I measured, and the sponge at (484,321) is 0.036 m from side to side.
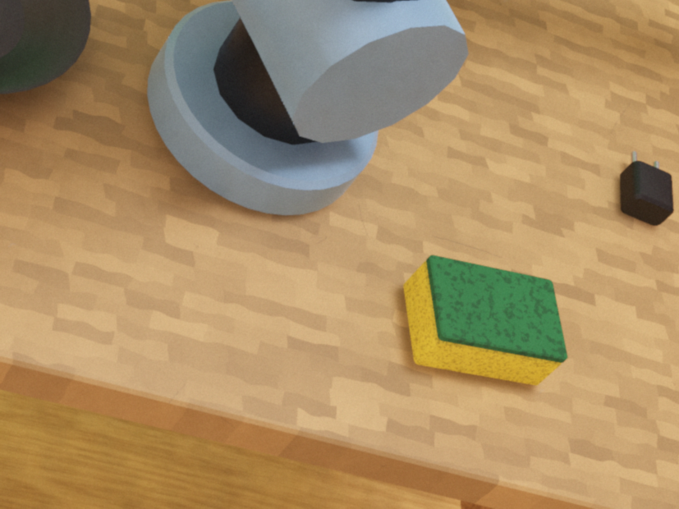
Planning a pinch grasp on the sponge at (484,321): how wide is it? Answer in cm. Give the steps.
Actual size = 3.6 cm (your figure)
So the width is 3.6 cm.
